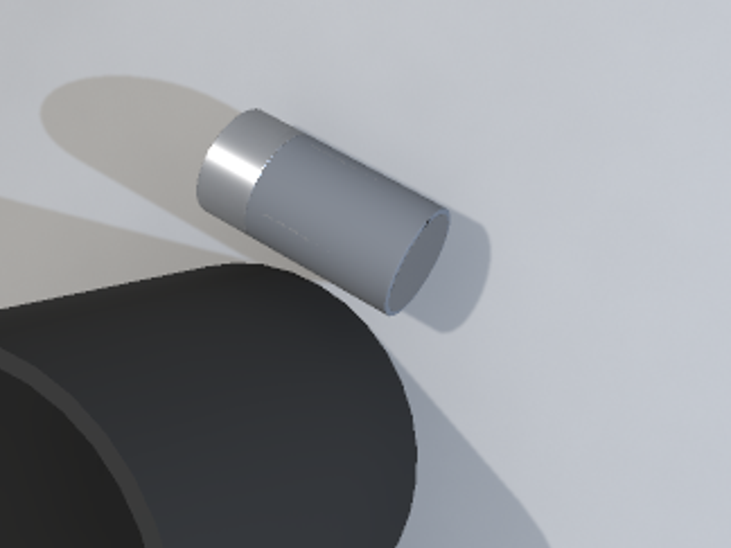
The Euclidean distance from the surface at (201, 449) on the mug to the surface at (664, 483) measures 105 mm.
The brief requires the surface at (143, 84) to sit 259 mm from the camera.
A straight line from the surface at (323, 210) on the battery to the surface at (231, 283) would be 27 mm long.
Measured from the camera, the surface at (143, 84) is 272 mm away.
